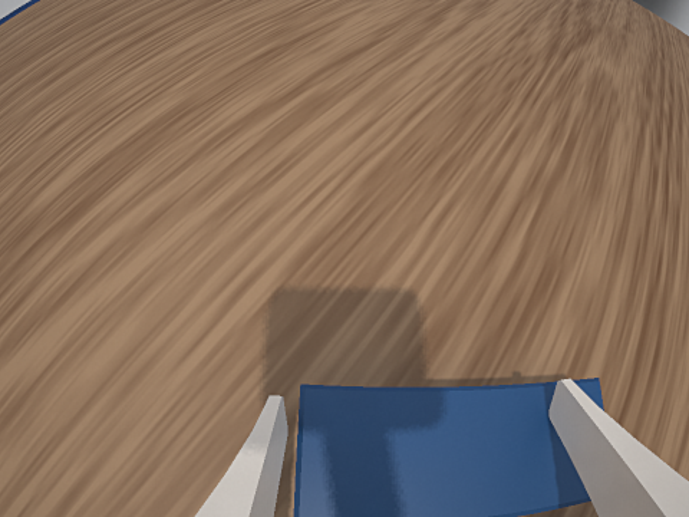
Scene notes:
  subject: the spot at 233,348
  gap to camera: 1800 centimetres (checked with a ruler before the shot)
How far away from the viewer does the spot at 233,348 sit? 1800 centimetres can't be right. It looks like about 12.8 centimetres.
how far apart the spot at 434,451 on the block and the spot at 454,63 22.7 centimetres.
